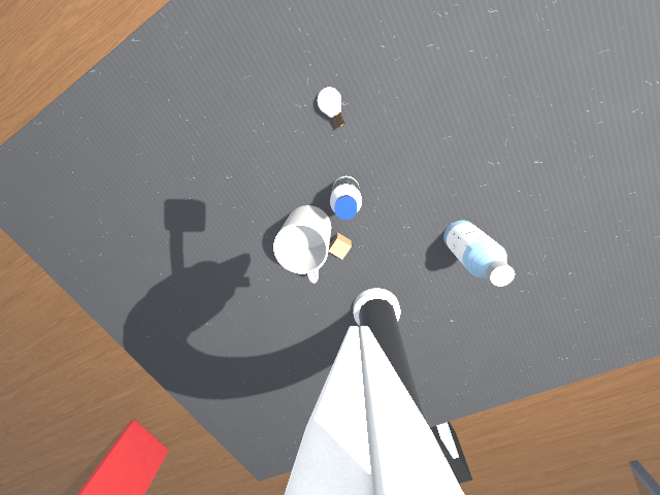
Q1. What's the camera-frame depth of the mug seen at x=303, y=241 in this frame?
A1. It's roughly 524 mm from the lens.

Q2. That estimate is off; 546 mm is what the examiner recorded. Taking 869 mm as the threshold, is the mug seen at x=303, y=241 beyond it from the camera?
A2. no

